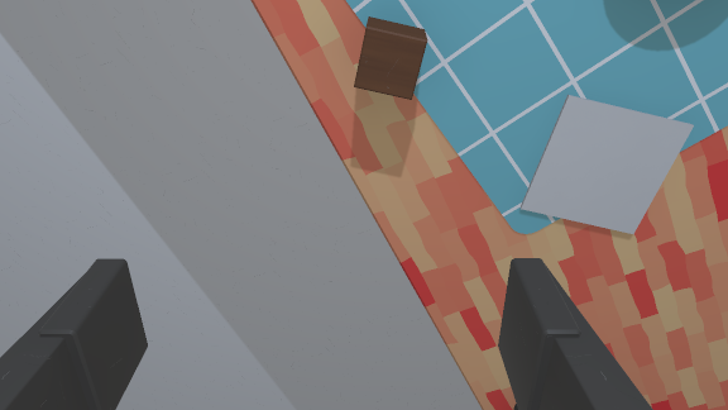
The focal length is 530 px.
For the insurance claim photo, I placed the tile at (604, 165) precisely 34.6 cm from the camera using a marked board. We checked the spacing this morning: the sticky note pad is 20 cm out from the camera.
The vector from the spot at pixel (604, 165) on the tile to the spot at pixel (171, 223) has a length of 96.8 cm.
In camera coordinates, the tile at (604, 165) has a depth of 34.6 cm.
